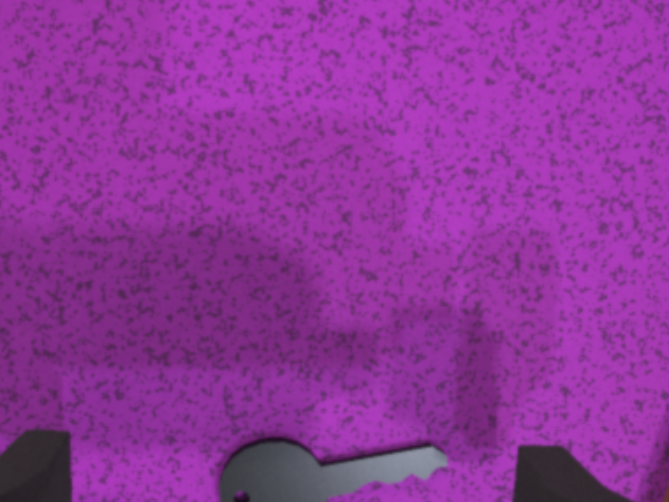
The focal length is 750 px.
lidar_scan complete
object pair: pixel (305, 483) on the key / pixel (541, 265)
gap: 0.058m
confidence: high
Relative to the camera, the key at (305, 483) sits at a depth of 0.137m.
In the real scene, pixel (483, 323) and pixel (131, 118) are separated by 0.072m, point to point.
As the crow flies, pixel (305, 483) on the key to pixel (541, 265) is 0.058m.
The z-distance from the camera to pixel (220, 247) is 0.131m.
